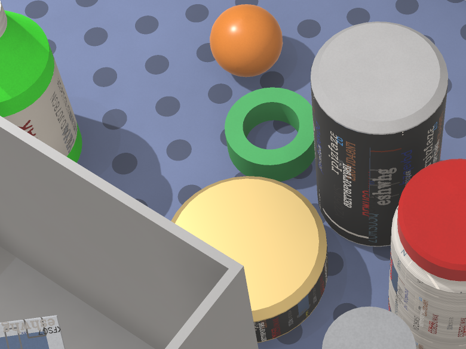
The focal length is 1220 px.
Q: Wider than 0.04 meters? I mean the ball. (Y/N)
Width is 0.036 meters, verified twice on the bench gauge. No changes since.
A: N
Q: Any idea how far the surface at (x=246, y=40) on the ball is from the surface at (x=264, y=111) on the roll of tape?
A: ~0.036 meters
